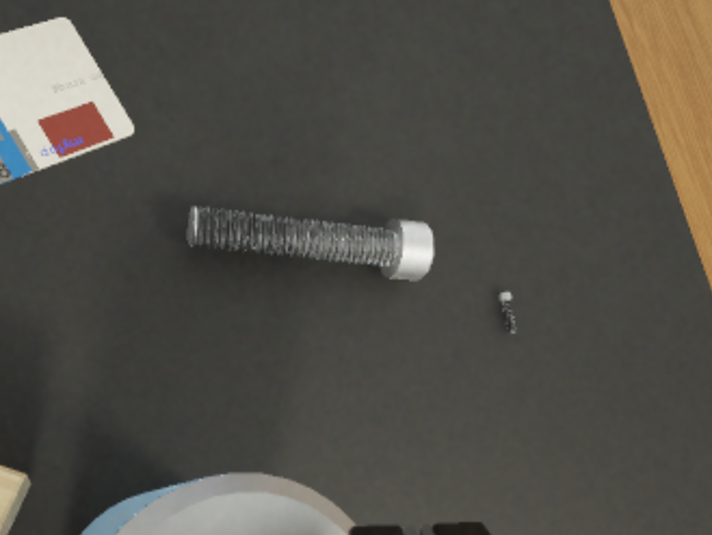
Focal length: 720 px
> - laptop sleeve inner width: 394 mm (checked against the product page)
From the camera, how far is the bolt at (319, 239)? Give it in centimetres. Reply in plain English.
Somewhere near 28.4cm.
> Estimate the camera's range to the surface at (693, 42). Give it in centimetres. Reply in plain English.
Roughly 158.4cm from the viewpoint.
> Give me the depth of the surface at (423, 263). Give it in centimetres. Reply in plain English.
Roughly 29.5cm from the viewpoint.
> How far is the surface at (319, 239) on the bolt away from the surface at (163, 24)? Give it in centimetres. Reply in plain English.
Straight line: 11.4cm.
